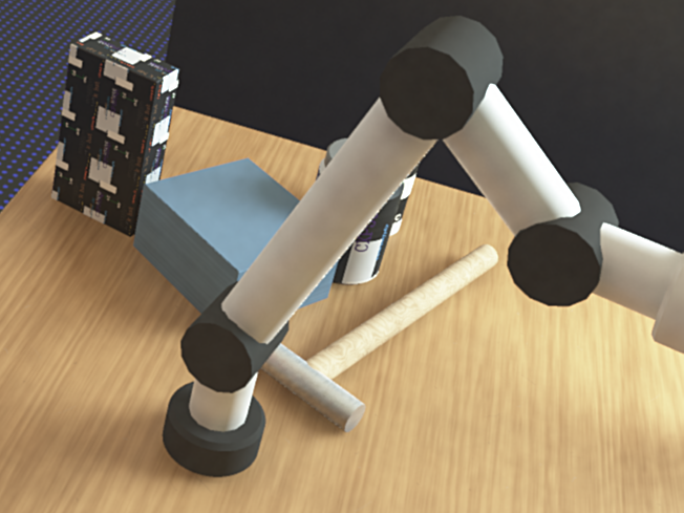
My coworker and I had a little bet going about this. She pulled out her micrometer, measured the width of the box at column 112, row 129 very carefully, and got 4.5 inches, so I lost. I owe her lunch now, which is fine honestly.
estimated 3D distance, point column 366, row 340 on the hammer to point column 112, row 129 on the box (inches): 13.3
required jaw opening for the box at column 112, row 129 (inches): 4.5
